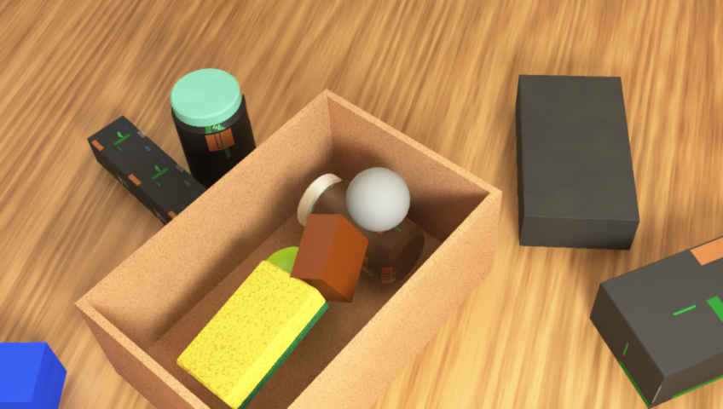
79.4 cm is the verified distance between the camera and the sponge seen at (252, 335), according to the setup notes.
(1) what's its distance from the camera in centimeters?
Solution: 79.4 cm
